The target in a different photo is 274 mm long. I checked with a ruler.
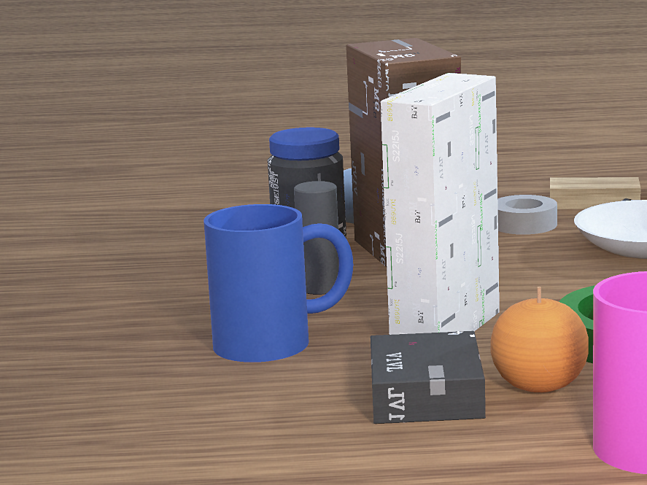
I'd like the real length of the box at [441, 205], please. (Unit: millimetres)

173 mm.

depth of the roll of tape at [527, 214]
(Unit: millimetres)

1299 mm.

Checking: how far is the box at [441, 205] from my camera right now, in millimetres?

1015 mm.

